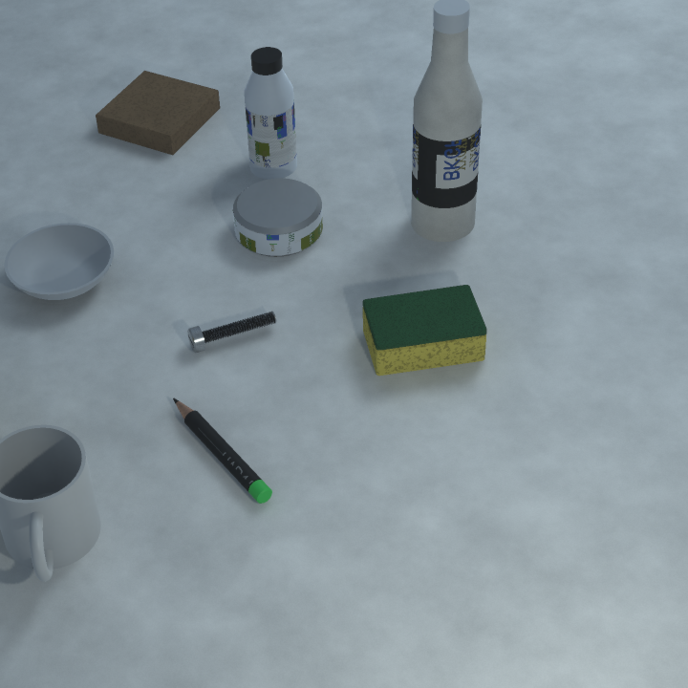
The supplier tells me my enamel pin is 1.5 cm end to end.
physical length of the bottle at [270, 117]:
13.5 cm
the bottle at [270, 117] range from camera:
131.7 cm
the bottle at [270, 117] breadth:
4.8 cm
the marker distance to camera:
108.8 cm
